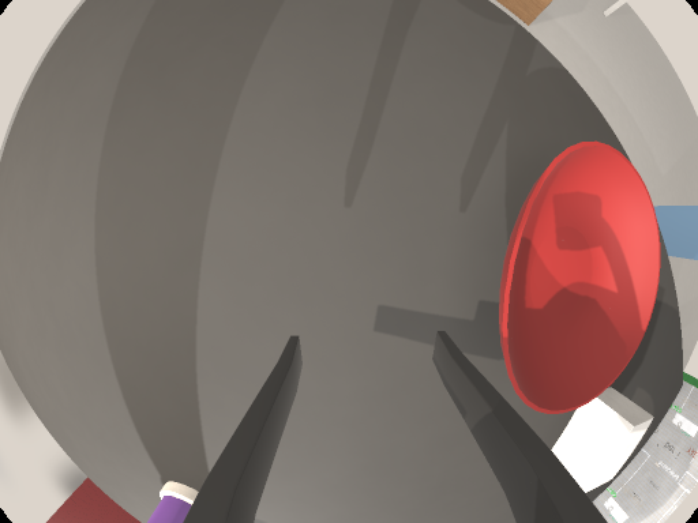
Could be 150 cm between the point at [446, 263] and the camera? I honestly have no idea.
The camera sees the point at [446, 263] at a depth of 16 cm.
